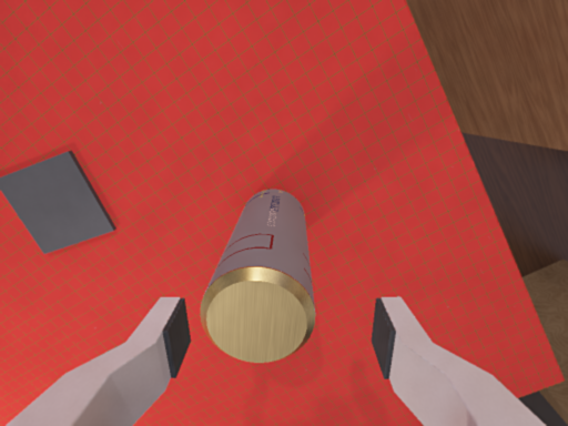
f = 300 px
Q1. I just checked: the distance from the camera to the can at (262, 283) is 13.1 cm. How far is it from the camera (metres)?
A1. 0.131 m

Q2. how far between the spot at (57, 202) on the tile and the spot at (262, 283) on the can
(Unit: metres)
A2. ~0.231 m

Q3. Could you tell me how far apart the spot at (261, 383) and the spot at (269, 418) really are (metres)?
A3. ~0.055 m

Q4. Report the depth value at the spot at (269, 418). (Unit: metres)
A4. ~0.352 m

